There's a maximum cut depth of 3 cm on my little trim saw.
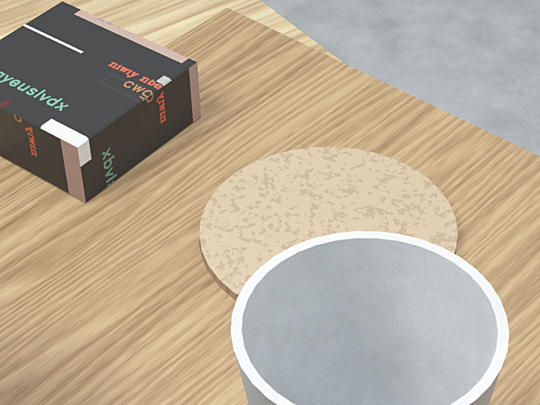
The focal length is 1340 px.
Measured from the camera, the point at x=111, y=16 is 66 cm away.
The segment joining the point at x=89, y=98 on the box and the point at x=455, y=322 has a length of 21 cm.
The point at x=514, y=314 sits 50 cm from the camera.
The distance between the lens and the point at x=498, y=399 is 47 cm.
